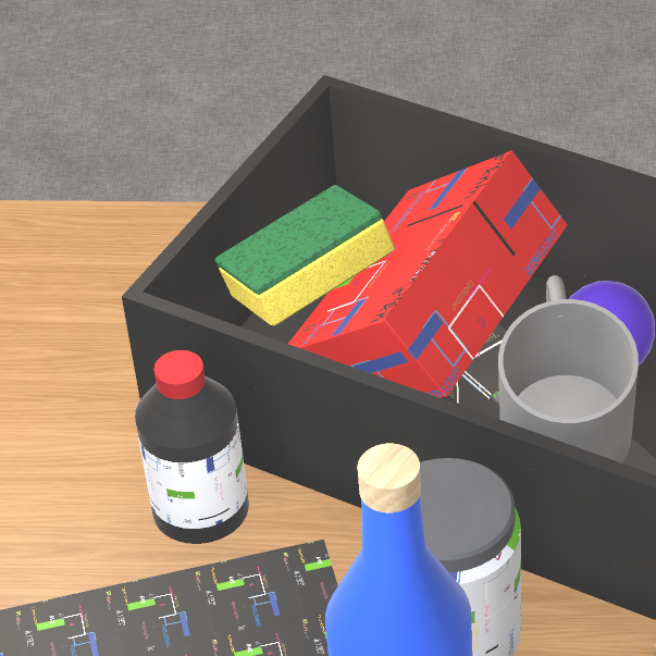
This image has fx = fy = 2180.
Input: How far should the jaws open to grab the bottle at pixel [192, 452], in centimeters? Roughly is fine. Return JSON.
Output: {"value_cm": 6}
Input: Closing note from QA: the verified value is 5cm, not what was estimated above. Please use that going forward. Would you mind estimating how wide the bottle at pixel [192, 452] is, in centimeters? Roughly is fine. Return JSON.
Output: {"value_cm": 5}
